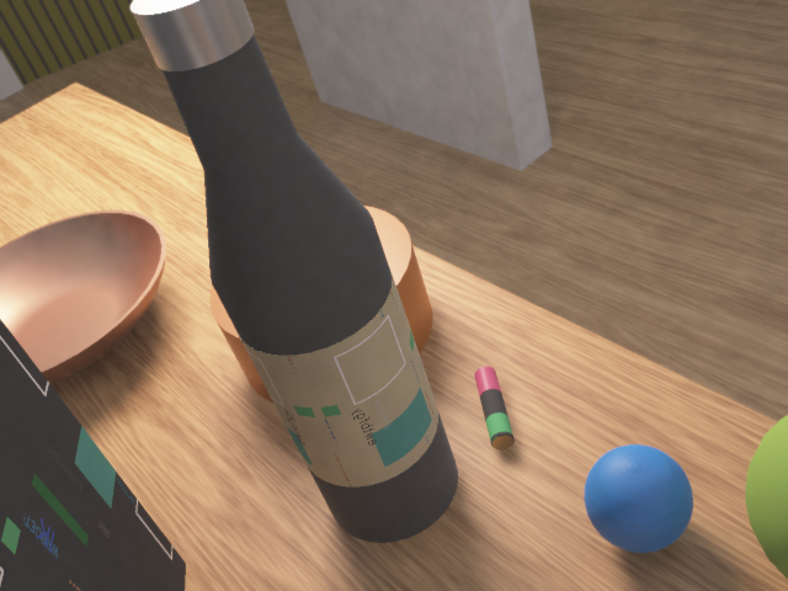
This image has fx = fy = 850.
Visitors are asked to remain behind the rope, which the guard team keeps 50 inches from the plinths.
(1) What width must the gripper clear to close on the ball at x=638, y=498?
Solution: Looks like 1.5 inches.
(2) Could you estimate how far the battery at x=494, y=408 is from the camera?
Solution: It's about 15.1 inches away.
